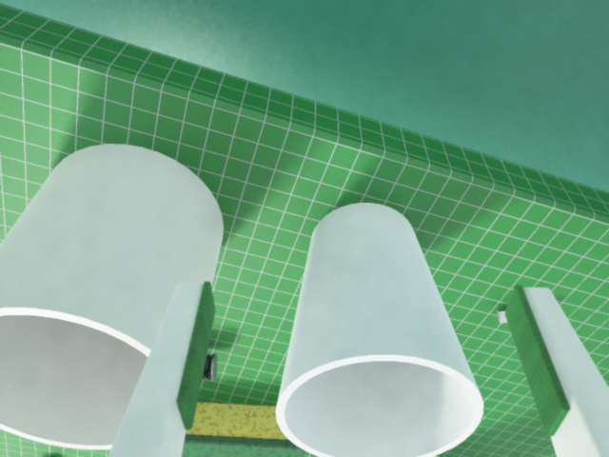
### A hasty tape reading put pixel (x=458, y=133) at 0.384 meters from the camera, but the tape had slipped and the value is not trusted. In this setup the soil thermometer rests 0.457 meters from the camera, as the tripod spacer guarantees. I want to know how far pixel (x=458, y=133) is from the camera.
approximately 1.191 meters

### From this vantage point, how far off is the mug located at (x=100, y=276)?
approximately 0.168 meters

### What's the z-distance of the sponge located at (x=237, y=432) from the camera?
approximately 0.337 meters

